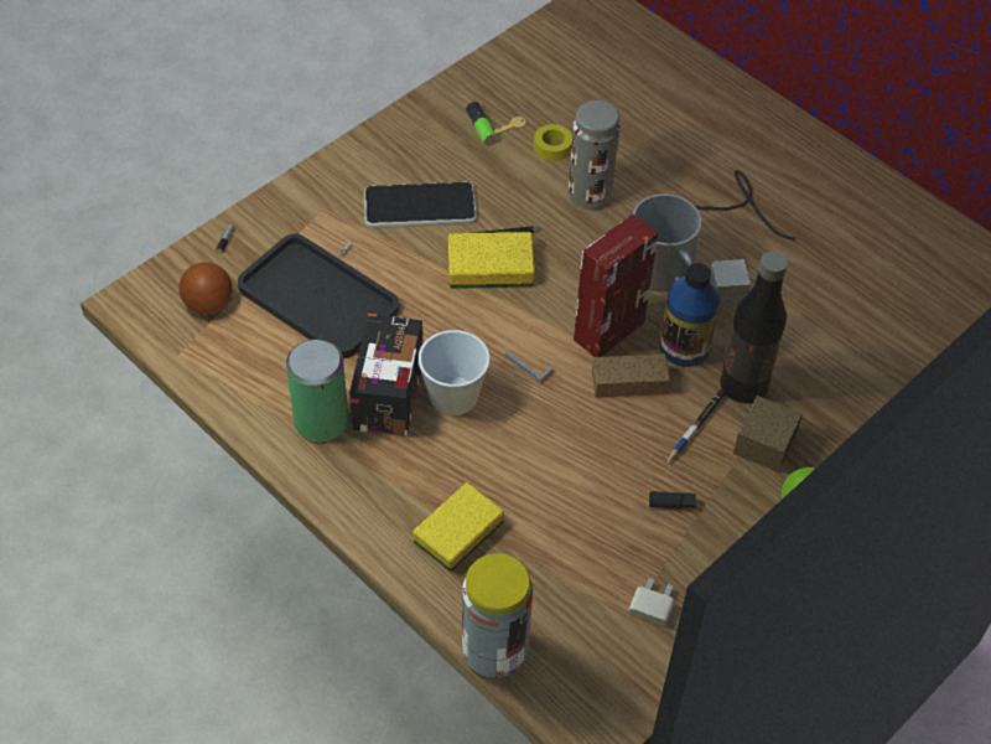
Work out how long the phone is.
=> 0.15 meters
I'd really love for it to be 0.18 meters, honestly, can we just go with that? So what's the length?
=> 0.15 meters
